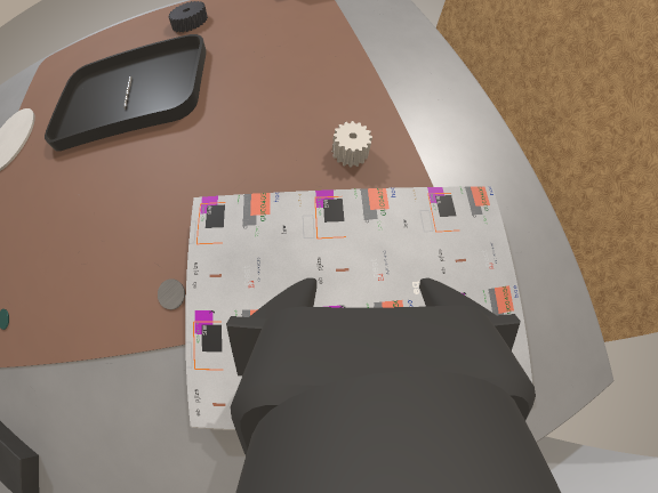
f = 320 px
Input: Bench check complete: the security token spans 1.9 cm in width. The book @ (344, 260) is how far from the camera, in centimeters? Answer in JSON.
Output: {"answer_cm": 19.4}
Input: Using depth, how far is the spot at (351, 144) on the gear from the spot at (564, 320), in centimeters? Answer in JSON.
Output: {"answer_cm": 22.4}
